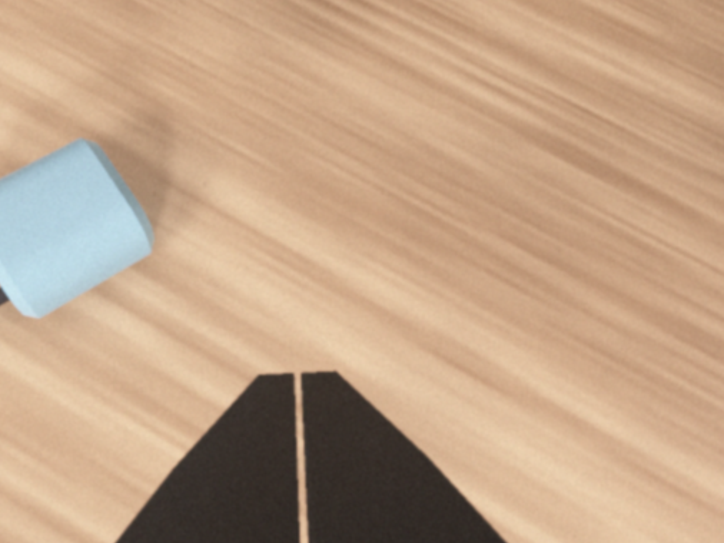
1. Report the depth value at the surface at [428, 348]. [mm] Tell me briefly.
Estimated at 208mm.
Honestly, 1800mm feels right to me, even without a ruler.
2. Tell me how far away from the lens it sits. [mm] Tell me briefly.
Estimated at 208mm.
